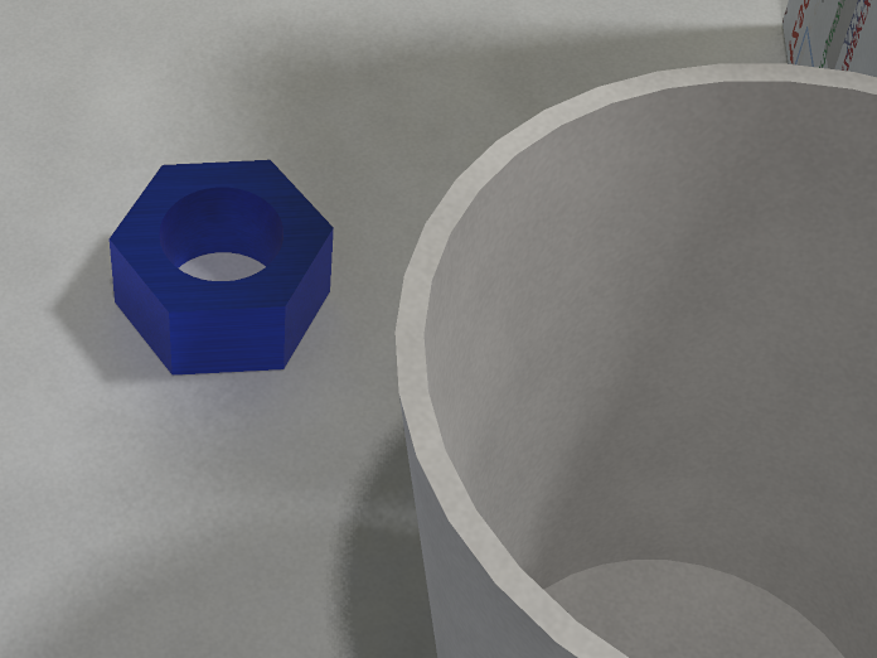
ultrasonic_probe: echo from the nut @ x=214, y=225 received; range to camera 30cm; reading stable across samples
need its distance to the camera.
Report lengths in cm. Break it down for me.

Depth = 30.0 cm, as given
Answer: 30.0 cm
